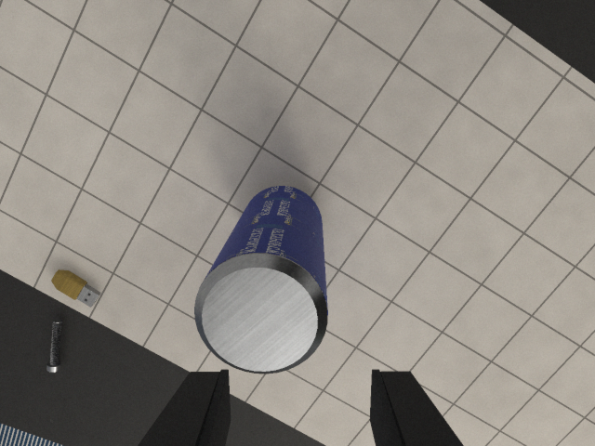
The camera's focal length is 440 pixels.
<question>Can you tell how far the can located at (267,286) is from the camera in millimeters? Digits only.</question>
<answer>166</answer>
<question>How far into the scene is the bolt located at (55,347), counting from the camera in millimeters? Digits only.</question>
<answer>326</answer>
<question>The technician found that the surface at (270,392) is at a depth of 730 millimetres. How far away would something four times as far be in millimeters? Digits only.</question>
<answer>2920</answer>
